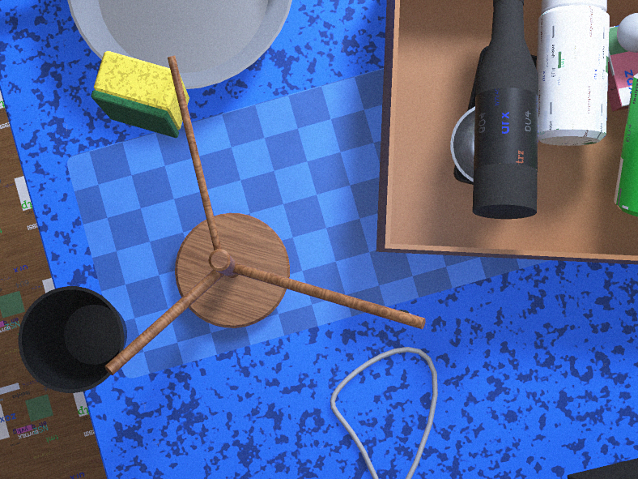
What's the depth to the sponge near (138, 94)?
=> 70.2 cm
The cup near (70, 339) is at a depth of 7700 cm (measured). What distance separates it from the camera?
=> About 90 cm, going by the photo. Is 7700 cm a typo?
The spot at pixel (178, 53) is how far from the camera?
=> 102.5 cm
